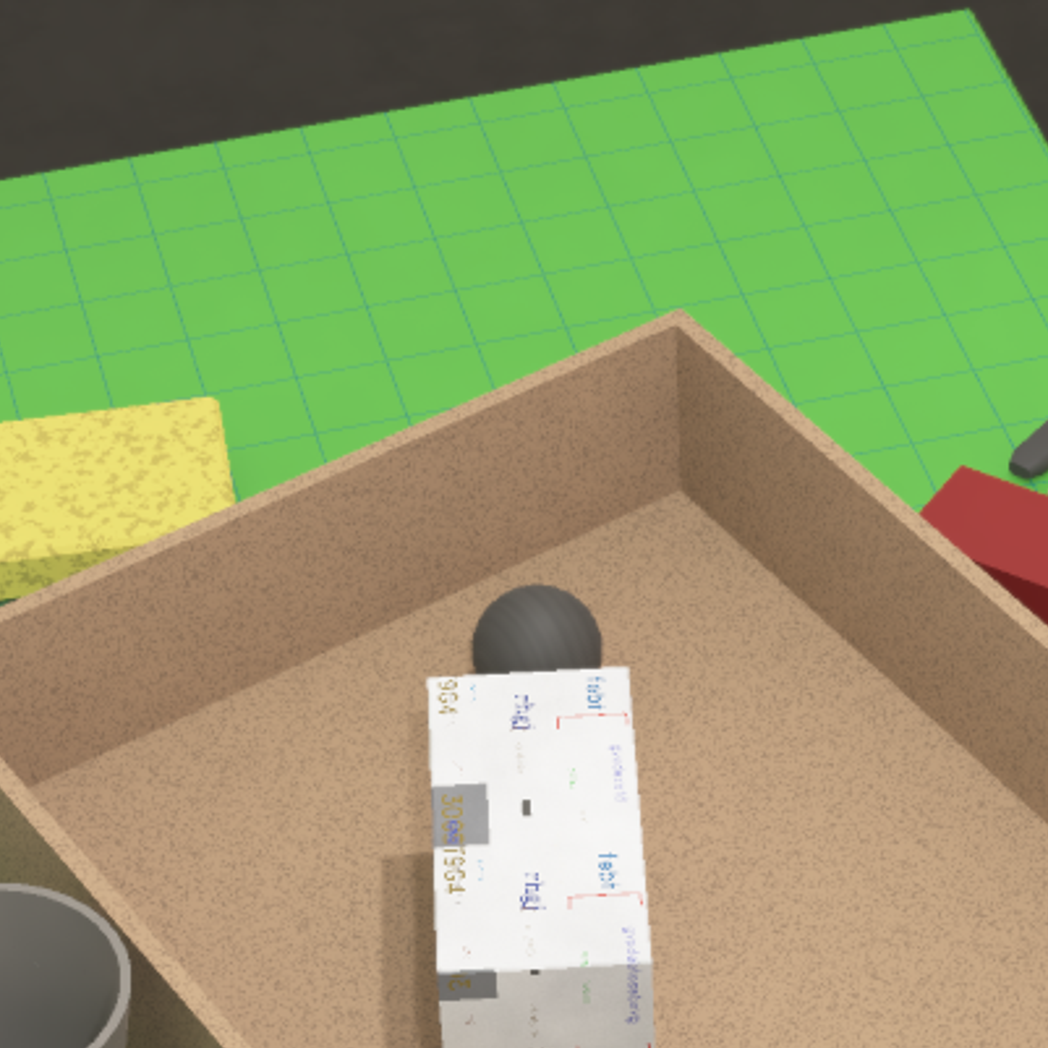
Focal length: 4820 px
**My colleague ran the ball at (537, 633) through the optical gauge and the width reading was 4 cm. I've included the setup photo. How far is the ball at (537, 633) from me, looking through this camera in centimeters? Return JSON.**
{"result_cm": 159}

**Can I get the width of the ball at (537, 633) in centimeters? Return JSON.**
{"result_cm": 4}

